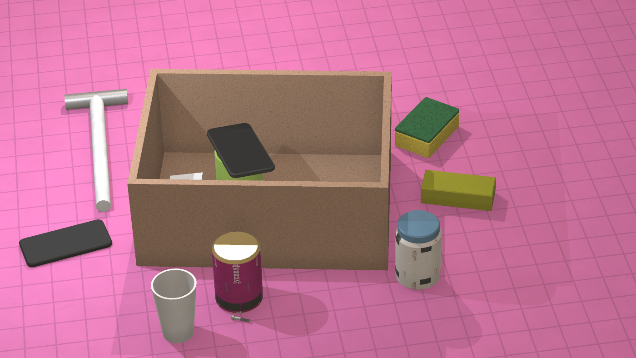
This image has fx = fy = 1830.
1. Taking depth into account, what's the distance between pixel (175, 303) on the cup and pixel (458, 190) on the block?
1.8 feet
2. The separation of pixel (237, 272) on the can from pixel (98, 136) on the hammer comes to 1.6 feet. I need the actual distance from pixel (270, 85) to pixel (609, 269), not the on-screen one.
2 feet
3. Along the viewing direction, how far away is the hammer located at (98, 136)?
10.1 feet
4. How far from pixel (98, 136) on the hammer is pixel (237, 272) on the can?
1.6 feet
